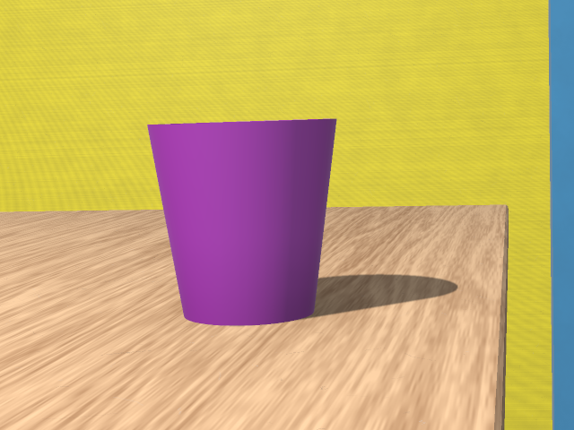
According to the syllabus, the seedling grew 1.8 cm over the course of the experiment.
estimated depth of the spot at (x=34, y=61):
305 cm.
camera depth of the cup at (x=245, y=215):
45 cm.
